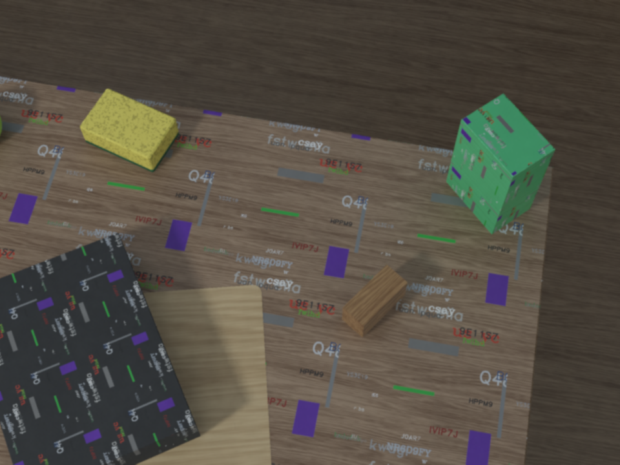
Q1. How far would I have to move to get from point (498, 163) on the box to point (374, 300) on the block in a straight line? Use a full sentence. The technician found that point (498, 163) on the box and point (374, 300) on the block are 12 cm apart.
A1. From point (498, 163) on the box to point (374, 300) on the block it is 12 cm.

